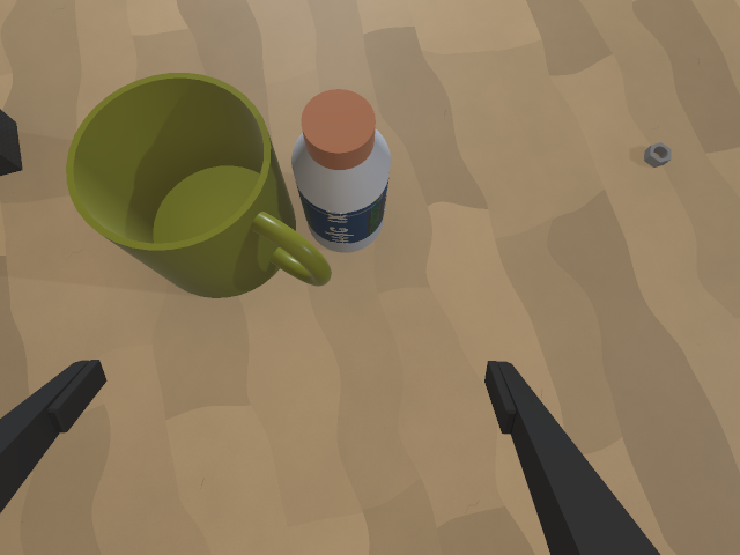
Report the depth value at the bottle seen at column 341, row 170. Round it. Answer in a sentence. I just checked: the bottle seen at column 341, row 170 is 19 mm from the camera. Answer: I think there's been a mix-up: it looks like 19 cm, not 19 mm.
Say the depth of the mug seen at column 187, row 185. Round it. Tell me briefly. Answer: Close to 27 cm.
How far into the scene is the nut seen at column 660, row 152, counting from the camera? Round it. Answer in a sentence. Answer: It's roughly 28 cm from the lens.
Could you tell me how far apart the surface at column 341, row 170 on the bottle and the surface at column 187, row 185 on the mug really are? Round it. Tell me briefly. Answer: 13 cm
